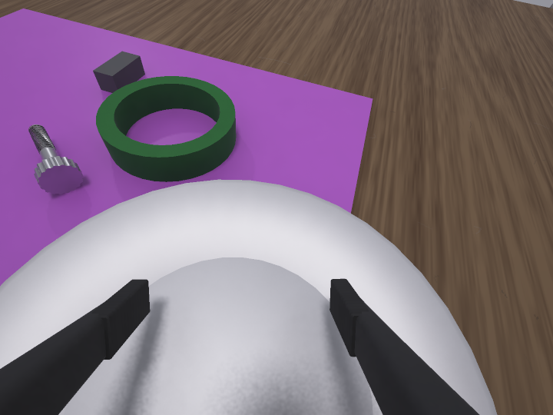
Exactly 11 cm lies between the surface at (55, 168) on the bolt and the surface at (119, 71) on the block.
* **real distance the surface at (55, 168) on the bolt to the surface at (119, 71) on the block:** 11 cm
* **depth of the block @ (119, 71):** 22 cm
